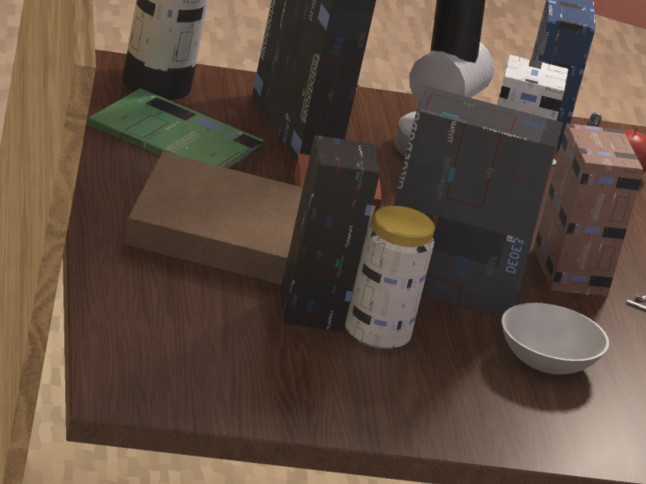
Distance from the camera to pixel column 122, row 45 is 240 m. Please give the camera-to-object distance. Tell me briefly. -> Roughly 5.22 m. The 240 m figure must have the wrong number or unit.
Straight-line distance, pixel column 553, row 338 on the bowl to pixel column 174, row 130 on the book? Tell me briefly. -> Just about 0.57 m.
